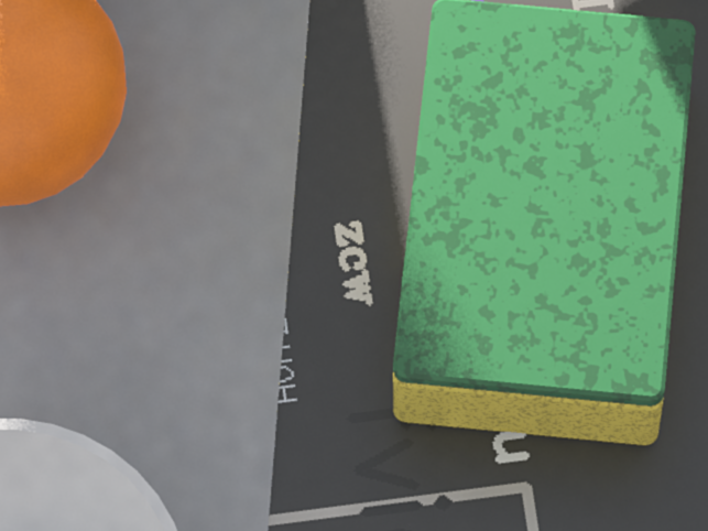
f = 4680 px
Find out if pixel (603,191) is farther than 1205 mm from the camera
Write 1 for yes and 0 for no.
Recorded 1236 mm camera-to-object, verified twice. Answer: 1
